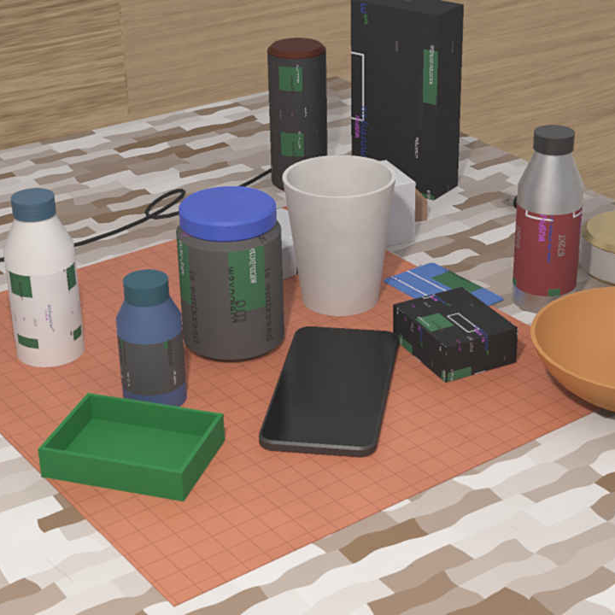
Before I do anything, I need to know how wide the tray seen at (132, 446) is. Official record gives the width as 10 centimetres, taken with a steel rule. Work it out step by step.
Actual size = 10.0 cm (given)
No estimate is needed, so the answer is 10.0 cm.
